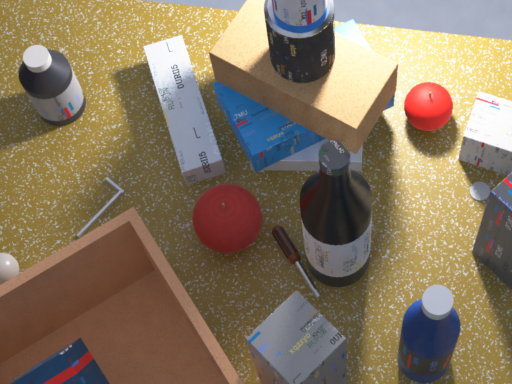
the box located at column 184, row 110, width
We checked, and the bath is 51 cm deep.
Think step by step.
Distance: about 135.0 cm
Opposite edges: (164, 115), (203, 104)
Apparent size = sqrt((203 - 164)^2 + (115 - 104)^2) = 41 px
Focal length: about 1100 px
Physical size = distance * apparent size / focal length = 135.0 * 41 / 1100 = 5.0 cm
